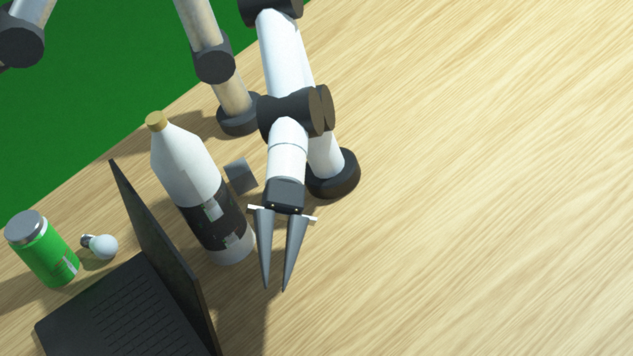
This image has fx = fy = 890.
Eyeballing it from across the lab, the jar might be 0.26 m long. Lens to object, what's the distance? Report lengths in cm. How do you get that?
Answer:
Physical span ~ 15.1 cm
Edges: (14, 216), (69, 281)
Span in pixels = sqrt((69 - 14)**2 + (281 - 216)**2) = 85 px
Depth = focal length * physical span / span in pixels = 890 * 15.1 / 85 = 158.1 cm
